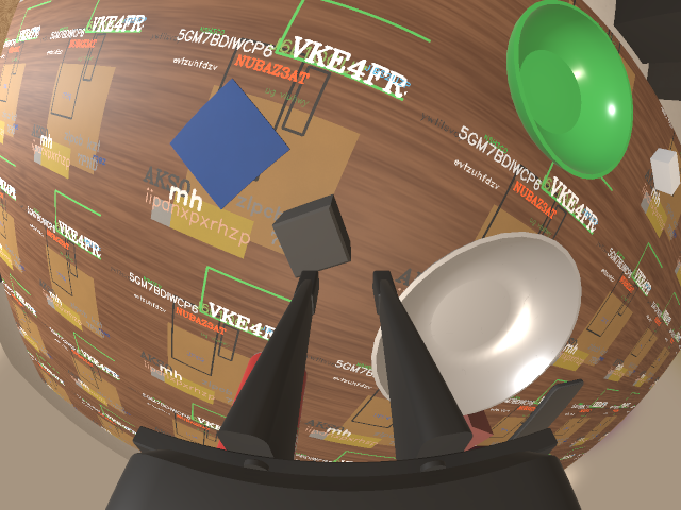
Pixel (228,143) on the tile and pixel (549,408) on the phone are 18.1 inches apart.
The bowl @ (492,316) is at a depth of 7.7 inches.
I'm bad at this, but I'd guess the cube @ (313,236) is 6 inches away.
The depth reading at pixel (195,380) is 9.5 inches.
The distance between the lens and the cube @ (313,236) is 5.6 inches.
